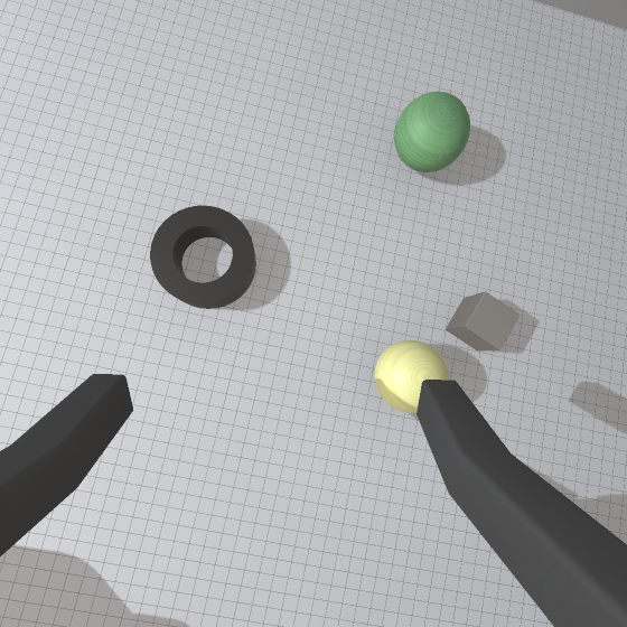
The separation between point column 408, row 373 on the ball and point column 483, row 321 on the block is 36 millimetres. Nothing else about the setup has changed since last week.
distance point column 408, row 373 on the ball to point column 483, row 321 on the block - 36 millimetres
